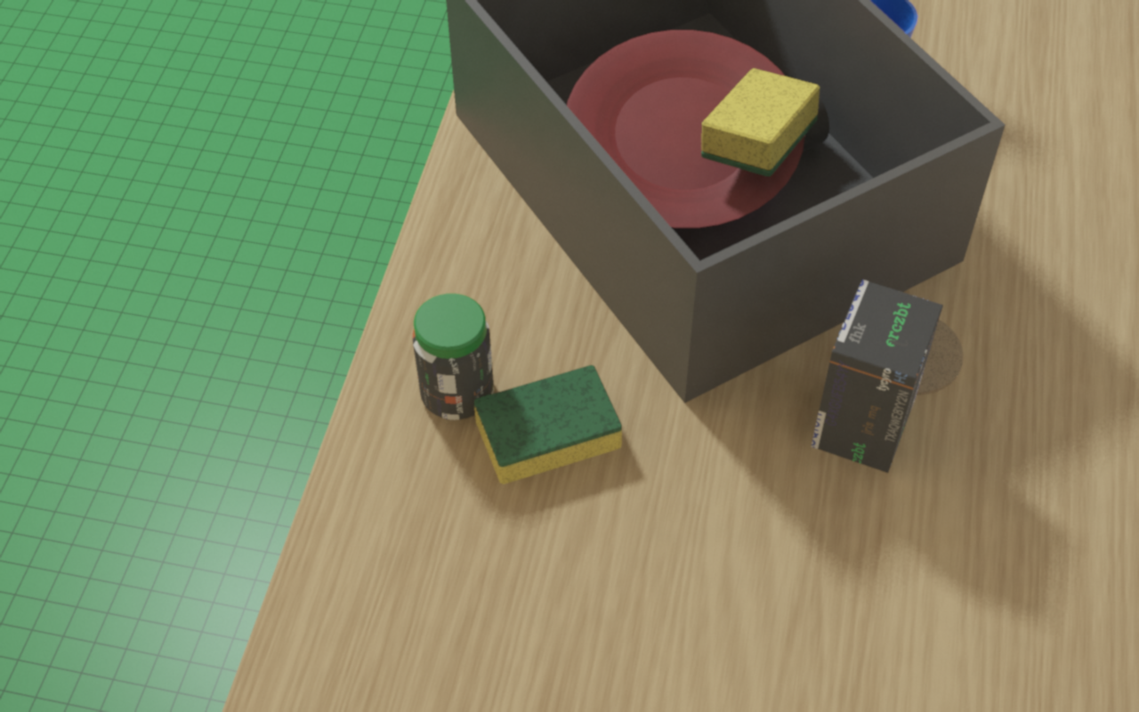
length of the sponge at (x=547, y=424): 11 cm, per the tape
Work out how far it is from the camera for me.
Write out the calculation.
Actual span = 11.0 cm (as stated)
Edge pixels: (484, 443), (612, 403)
Span in the image = √((612 − 484)² + (443 − 403)²) = 134 px
Focal length ≈ 1540 px
Depth = focal length × actual span / span in the image = 1540 × 11.0 / 134 = 126.4 cm
